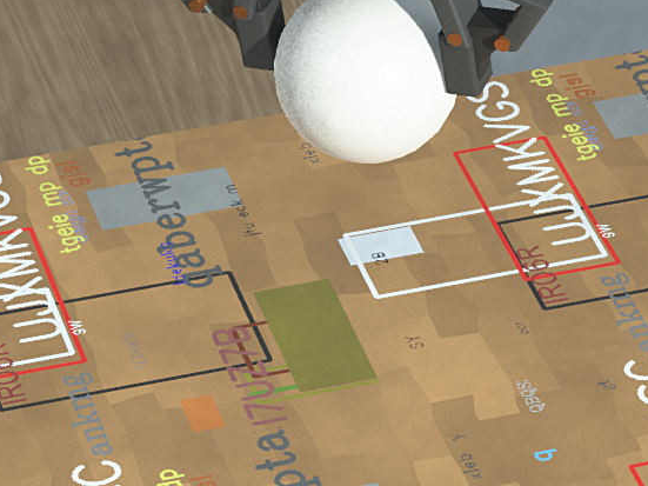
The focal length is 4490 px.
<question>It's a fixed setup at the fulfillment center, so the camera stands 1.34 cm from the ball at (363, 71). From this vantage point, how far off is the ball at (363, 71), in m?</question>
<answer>It looks closer to 1.34 metres, so I'd double-check that 1.34 cm.</answer>
